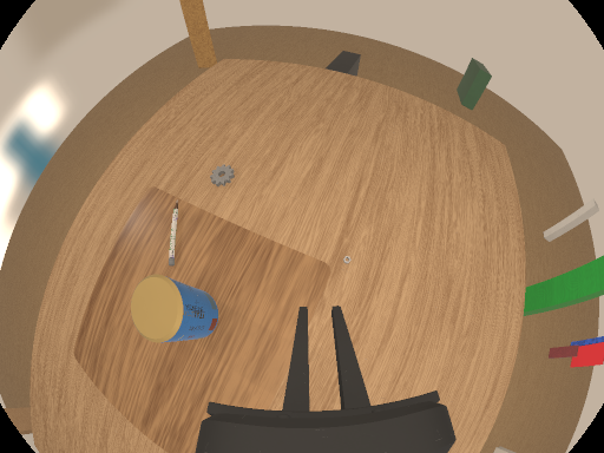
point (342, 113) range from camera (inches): 17.9
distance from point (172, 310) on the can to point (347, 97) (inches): 22.6
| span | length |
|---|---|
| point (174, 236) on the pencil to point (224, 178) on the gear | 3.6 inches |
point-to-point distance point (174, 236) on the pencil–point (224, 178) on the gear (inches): 3.6
